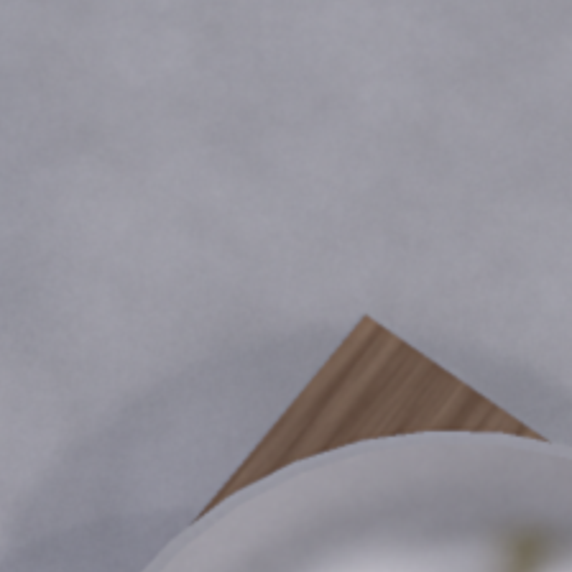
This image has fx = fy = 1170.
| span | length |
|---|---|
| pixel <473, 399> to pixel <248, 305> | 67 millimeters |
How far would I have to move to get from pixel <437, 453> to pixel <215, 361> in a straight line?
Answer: 80 millimeters
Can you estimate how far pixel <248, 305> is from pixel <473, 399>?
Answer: 67 millimeters
